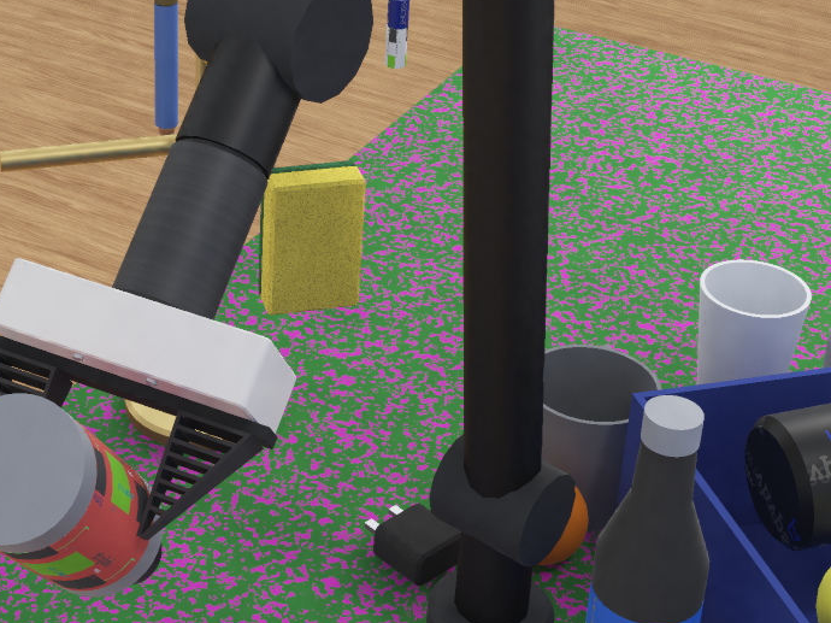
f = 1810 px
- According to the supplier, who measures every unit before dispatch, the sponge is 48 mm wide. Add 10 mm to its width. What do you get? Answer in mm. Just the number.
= 58
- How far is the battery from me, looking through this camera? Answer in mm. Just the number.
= 978
